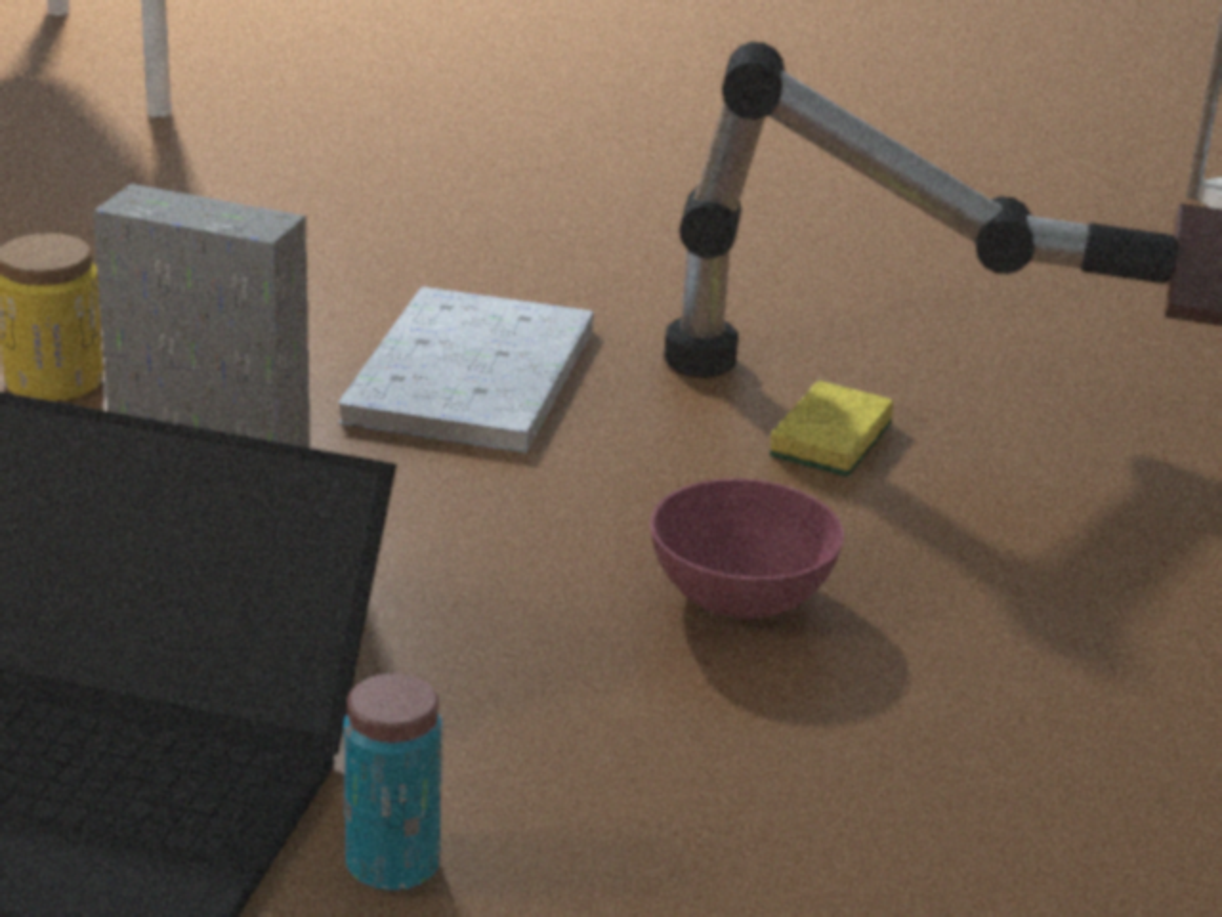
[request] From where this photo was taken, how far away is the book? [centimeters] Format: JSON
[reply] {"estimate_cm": 203}
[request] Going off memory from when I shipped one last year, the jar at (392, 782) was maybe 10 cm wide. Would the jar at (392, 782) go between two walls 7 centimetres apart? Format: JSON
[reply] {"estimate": true}
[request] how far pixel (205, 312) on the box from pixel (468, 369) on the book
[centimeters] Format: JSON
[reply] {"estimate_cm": 29}
